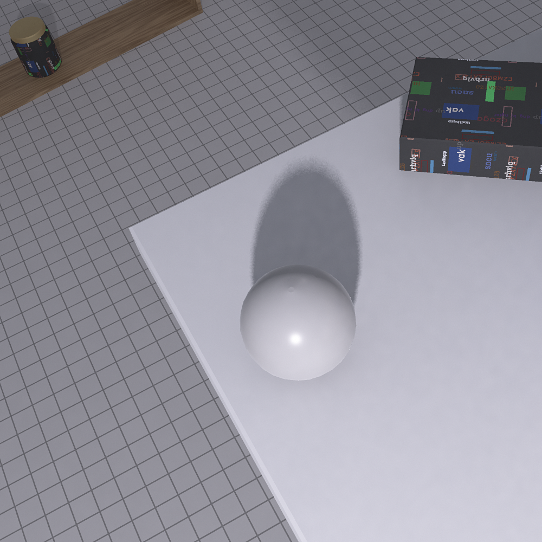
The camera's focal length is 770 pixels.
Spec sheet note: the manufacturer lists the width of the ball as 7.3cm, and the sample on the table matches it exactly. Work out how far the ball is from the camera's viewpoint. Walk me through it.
True span ~ 7.3 cm (your figure)
Endpoints: (240, 322), (355, 322)
Apparent span = 355 - 240 = 115 px
Distance from the camera = focal length * true span / apparent span = 770 * 7.3 / 115 = 48.9 cm
